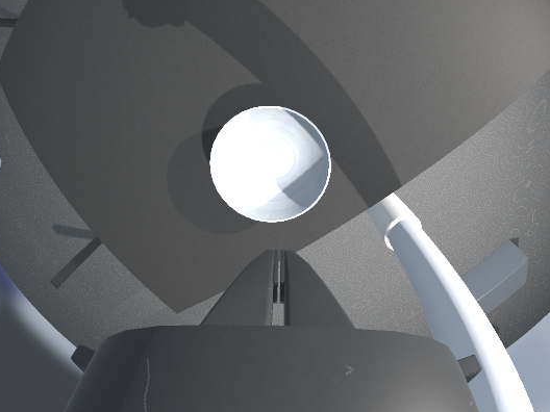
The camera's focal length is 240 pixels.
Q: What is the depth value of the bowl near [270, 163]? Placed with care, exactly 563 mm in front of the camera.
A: 563 mm
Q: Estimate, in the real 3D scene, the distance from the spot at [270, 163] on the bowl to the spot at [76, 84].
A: 634 mm
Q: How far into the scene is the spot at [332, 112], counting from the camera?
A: 509 mm
